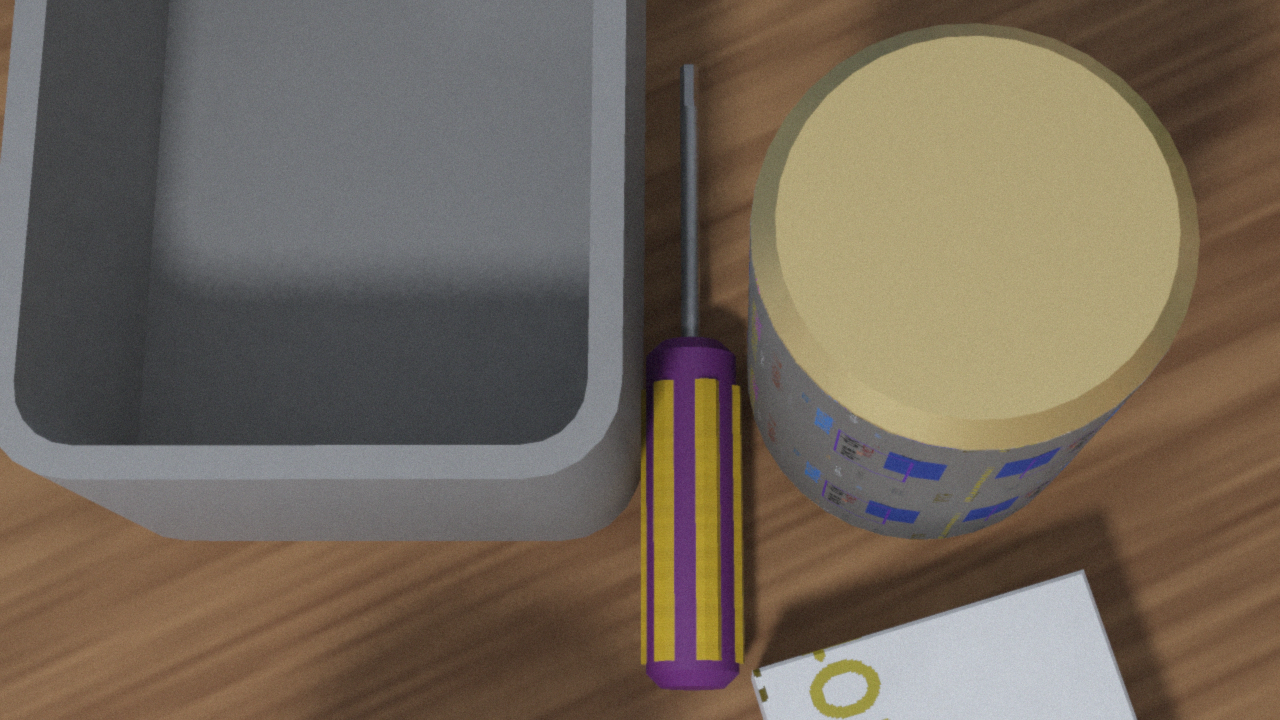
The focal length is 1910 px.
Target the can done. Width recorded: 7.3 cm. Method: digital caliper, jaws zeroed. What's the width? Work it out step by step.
Physical span = 7.3 cm (as stated)
Answer: 7.3 cm
